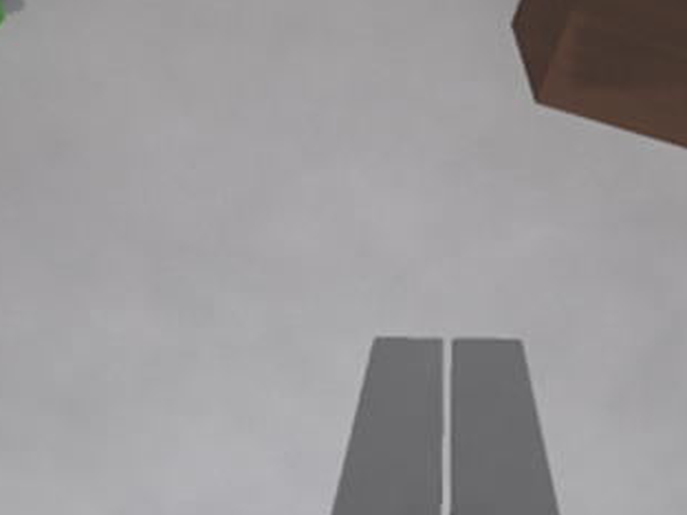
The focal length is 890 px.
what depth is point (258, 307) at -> 28.8 centimeters
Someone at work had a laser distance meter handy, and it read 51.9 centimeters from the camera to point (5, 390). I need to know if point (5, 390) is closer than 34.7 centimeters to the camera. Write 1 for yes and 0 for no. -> 0
